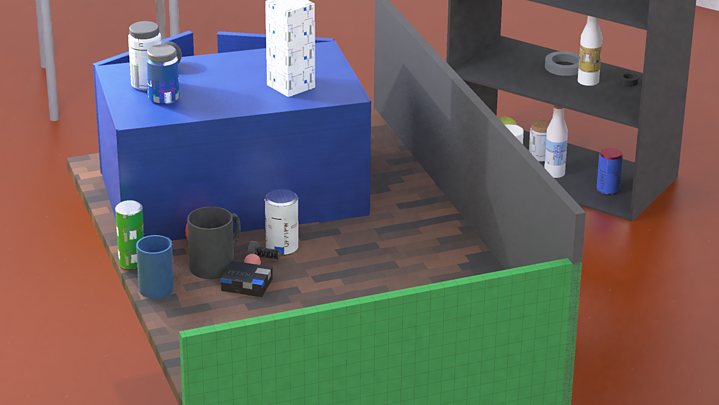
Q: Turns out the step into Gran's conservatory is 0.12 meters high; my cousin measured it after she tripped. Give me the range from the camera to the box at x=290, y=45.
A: Roughly 3.78 meters
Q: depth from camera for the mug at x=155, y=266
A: Roughly 3.63 meters
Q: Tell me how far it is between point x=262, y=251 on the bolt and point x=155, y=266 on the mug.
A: Roughly 0.25 meters
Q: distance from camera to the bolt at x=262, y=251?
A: Roughly 3.77 meters
